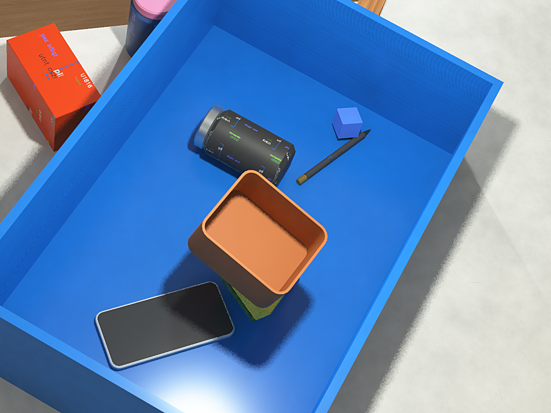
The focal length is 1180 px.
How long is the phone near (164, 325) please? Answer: 0.16m
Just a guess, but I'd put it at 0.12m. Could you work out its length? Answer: 0.16m
